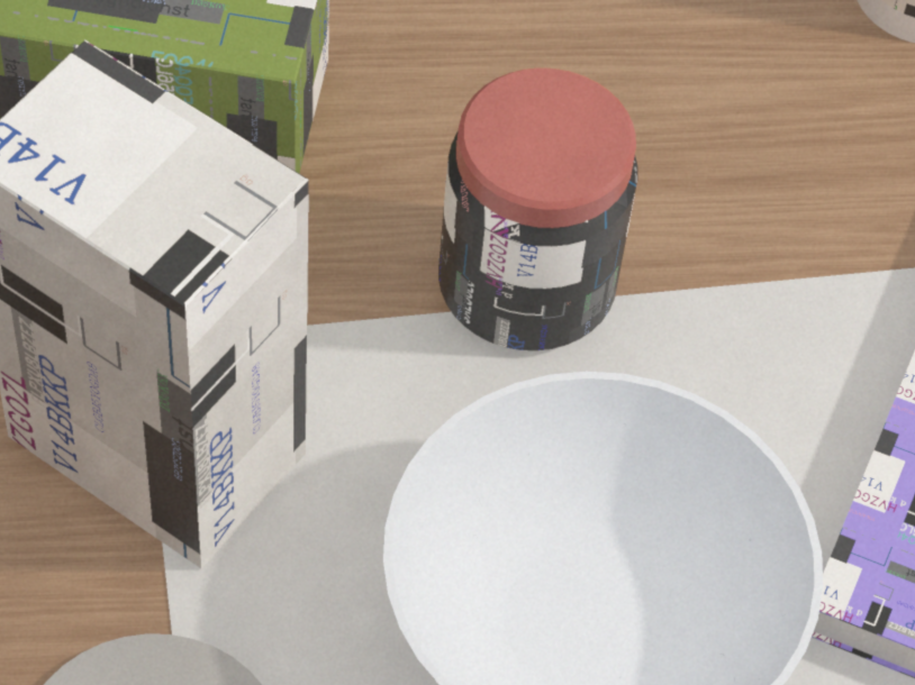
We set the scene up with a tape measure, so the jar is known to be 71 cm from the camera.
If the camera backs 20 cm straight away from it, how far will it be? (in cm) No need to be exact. 91 cm
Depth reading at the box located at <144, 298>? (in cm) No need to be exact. 63 cm
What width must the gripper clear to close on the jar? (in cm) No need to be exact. 5 cm
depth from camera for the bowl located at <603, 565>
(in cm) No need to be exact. 73 cm
